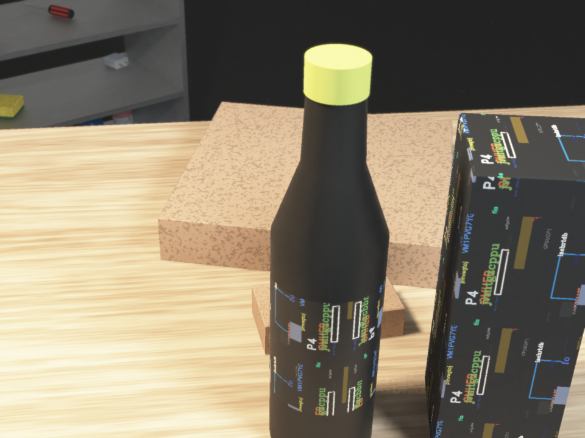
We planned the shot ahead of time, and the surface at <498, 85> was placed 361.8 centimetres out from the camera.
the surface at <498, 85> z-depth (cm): 361.8
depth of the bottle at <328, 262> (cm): 57.4
